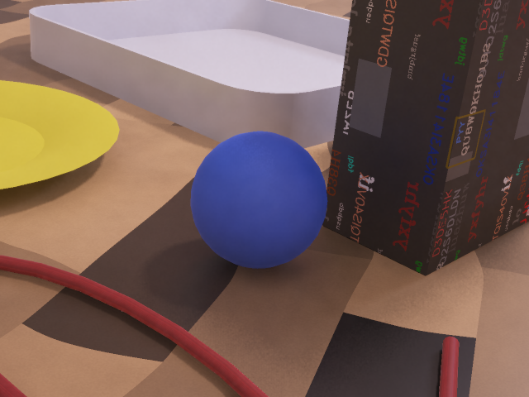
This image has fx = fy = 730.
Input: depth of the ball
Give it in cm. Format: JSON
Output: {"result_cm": 27.7}
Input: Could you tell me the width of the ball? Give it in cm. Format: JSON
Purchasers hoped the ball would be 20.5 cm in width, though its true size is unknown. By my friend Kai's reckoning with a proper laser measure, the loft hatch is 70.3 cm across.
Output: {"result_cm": 5.5}
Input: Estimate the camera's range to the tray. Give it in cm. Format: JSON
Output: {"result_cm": 66.9}
